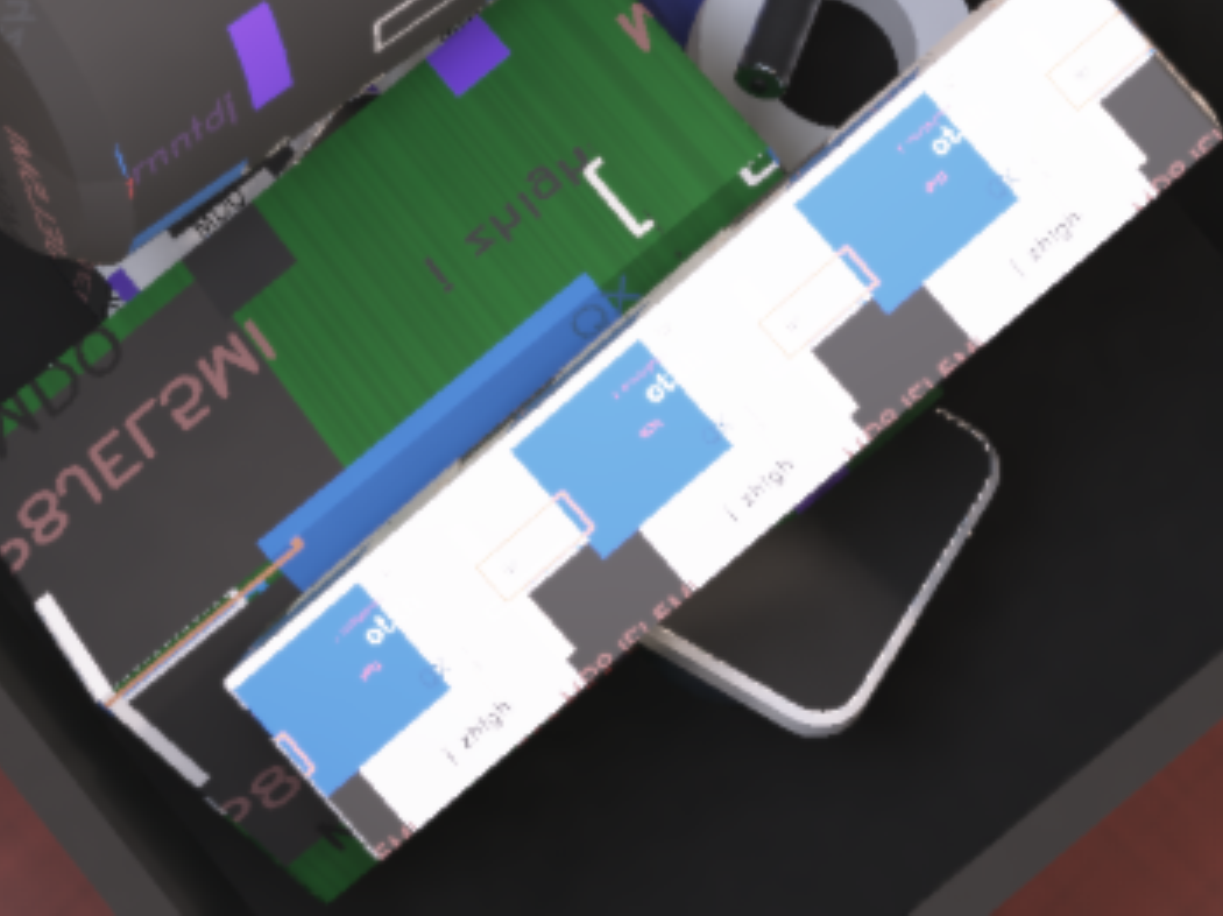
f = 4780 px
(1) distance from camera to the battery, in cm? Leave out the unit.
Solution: 92.9
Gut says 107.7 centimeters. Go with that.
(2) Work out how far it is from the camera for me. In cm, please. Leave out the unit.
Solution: 92.9
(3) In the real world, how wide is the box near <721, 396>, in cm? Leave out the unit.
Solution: 4.1
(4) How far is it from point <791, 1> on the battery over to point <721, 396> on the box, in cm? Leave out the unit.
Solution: 15.9
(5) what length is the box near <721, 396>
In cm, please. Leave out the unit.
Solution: 18.5
